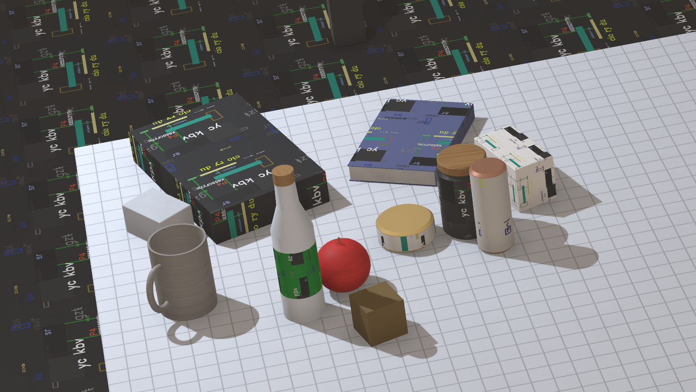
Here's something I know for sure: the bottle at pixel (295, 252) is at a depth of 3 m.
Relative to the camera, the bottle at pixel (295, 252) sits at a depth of 3 m.
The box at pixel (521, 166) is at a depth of 3.2 m.
